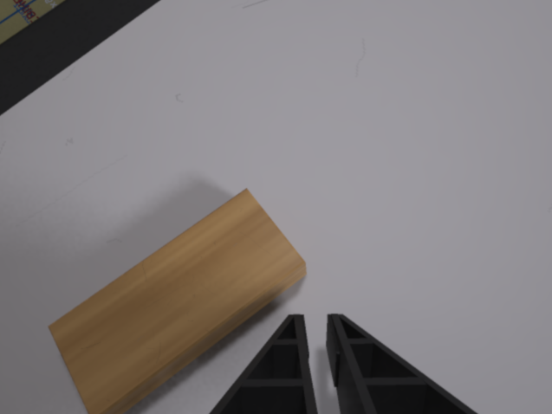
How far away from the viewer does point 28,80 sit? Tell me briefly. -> The range from the camera to point 28,80 is 16.5 cm.
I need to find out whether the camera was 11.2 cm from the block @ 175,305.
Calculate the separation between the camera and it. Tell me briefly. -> The block @ 175,305 sits 10.8 cm from the camera.
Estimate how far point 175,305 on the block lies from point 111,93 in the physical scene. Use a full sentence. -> The 3D distance between point 175,305 on the block and point 111,93 comes to 9.6 cm.
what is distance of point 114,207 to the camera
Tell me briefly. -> Point 114,207 has a depth from the camera of 14 cm.
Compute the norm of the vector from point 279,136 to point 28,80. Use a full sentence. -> A string stretched from point 279,136 to point 28,80 would measure 11 cm.
